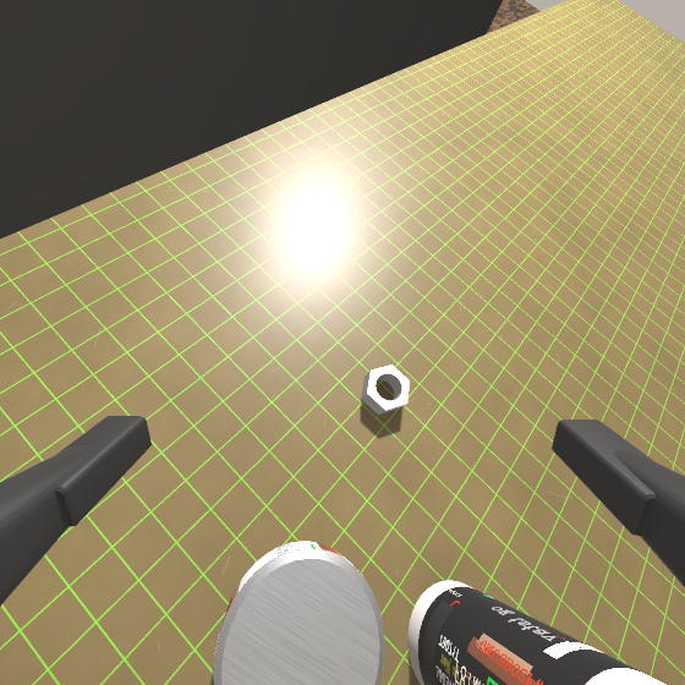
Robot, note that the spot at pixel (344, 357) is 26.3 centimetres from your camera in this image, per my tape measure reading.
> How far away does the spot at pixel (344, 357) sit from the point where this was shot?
26.3 centimetres
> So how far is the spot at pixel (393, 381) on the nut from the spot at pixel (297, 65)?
around 65.8 centimetres
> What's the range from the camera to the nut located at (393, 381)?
around 25.5 centimetres
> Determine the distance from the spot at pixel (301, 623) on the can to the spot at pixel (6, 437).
around 20.3 centimetres
